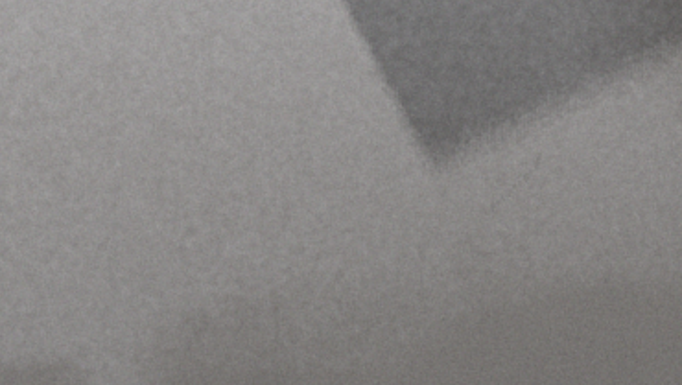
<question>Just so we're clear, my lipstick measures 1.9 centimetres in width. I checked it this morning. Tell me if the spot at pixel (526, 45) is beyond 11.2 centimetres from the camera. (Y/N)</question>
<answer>Y.</answer>
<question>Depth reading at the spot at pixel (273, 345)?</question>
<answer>About 13.4 centimetres.</answer>
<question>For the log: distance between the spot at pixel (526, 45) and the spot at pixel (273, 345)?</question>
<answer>About 5.5 centimetres.</answer>
